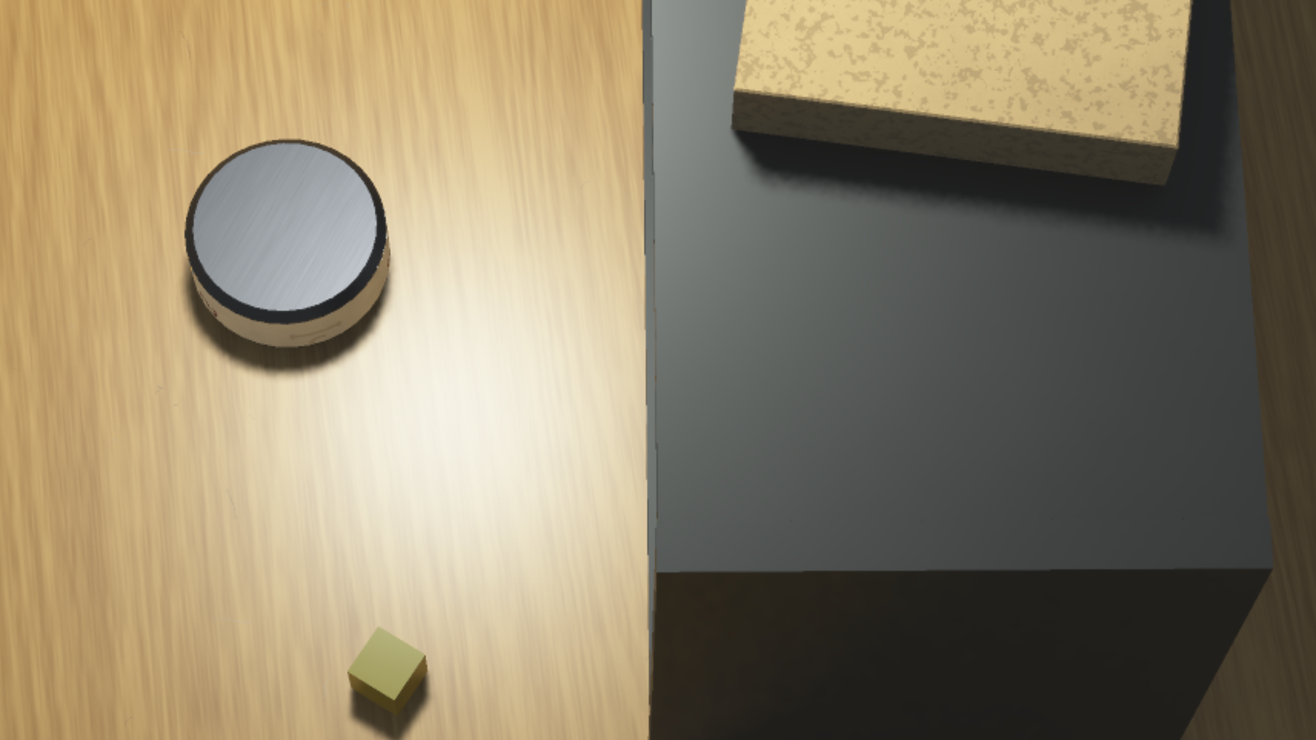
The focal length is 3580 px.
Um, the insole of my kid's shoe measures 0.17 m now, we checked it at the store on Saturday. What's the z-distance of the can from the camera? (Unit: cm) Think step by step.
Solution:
Real size ≈ 8.4 cm
Edges: (188, 257), (386, 229)
Size in pixels = √((386 − 188)² + (257 − 229)²) = 200 px
Depth = focal length × real size ÷ size in pixels = 3580 × 8.4 ÷ 200 = 150.4 cm
